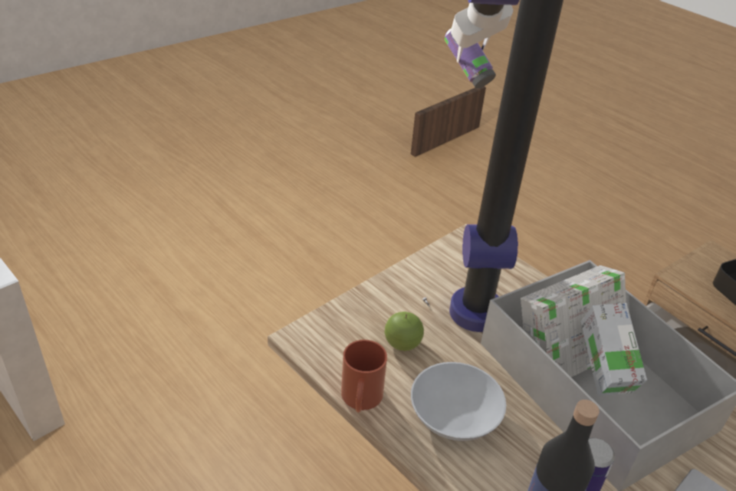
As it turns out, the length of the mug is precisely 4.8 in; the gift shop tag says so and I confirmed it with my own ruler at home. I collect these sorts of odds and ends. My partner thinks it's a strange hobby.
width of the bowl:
6.5 in
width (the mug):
3 in
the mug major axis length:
4.8 in
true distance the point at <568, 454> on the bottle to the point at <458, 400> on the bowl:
13.9 in
